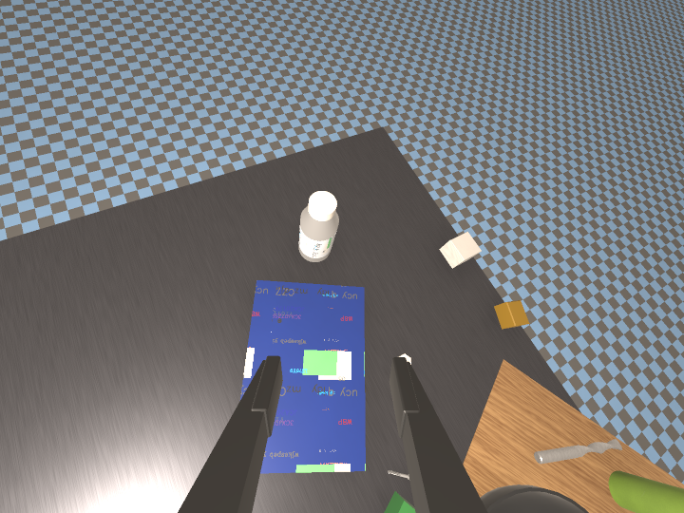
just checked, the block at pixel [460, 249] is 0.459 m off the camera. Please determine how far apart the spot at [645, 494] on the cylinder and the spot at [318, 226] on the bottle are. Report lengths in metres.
0.515 m
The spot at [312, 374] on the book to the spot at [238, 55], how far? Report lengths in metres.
1.804 m
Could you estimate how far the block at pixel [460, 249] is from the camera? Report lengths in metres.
0.459 m
